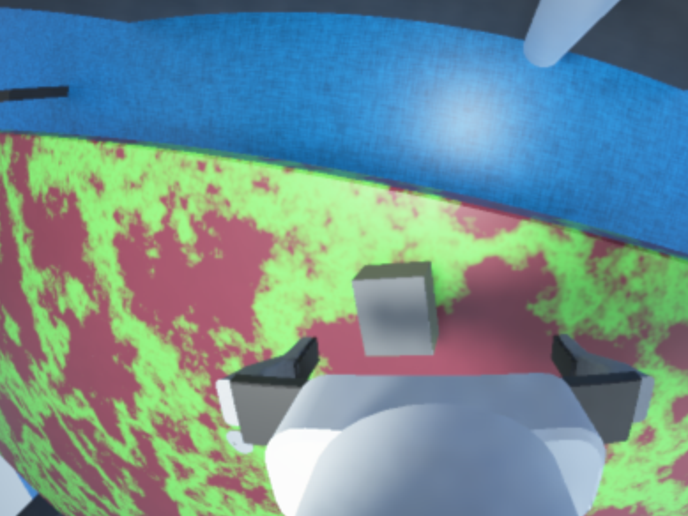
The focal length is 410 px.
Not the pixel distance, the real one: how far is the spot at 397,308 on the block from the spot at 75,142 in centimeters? Roughly 32.7 centimetres
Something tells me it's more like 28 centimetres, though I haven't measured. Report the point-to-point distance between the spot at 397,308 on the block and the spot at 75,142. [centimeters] Roughly 32.7 centimetres
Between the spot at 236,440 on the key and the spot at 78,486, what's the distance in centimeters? Roughly 56.9 centimetres
